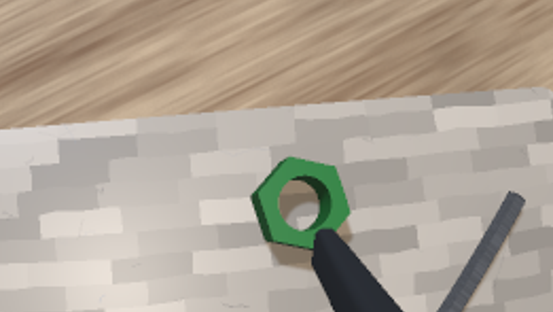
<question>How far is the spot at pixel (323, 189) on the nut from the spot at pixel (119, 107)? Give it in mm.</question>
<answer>86</answer>
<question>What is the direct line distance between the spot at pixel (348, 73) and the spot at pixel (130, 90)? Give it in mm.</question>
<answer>91</answer>
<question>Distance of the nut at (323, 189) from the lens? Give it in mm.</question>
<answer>265</answer>
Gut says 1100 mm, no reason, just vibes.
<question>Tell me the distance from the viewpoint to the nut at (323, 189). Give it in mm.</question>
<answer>265</answer>
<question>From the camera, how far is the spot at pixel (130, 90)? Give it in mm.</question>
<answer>265</answer>
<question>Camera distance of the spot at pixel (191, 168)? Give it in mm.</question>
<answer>266</answer>
